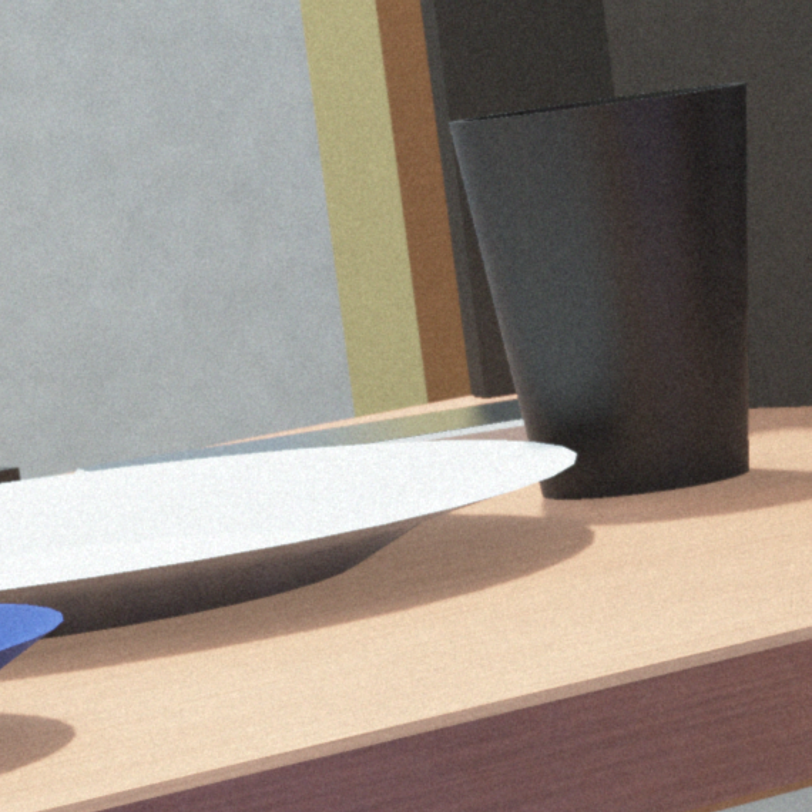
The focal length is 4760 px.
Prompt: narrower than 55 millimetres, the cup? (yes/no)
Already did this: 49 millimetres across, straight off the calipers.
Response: Yes

